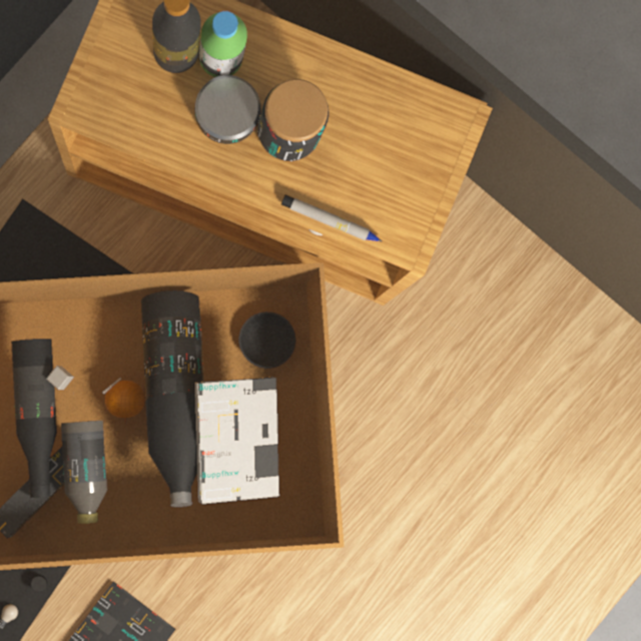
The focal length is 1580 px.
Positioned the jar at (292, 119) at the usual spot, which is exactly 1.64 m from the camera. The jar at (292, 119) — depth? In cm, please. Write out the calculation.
Depth = 164.0 cm (given)
No estimate is needed, so the answer is 164.0 cm.
